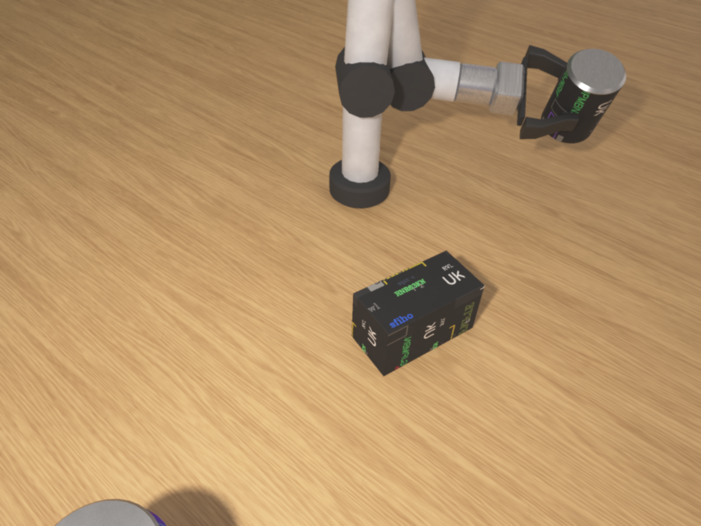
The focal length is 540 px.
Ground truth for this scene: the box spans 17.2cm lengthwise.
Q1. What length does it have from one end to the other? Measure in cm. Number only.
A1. 17.2

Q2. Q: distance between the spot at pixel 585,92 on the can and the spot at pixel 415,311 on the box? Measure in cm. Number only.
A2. 42.7

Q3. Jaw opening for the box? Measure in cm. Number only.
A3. 11.1

